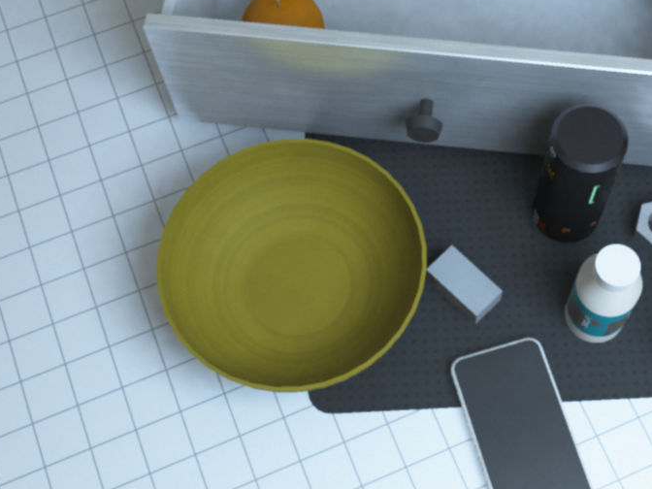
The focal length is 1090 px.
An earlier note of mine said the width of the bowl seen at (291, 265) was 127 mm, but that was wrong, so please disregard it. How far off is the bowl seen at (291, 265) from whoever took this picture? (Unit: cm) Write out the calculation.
Physical size ≈ 19.4 cm
Endpoints: (156, 265), (426, 265)
Size in the image = 426 - 156 = 270 px
Depth = focal length × physical size / size in the image = 1090 × 19.4 / 270 = 78.3 cm
